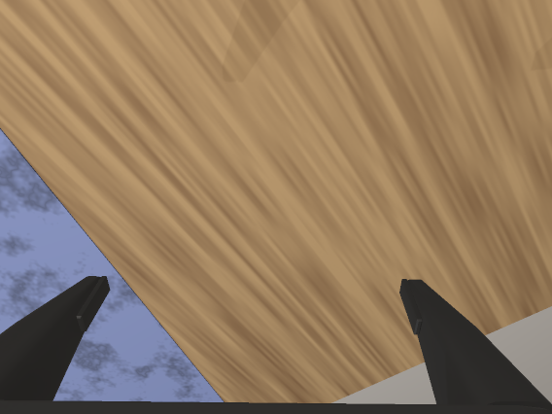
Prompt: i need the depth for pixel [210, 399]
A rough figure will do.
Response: around 9 inches

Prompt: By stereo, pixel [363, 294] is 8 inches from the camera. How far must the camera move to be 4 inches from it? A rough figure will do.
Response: 4 inches

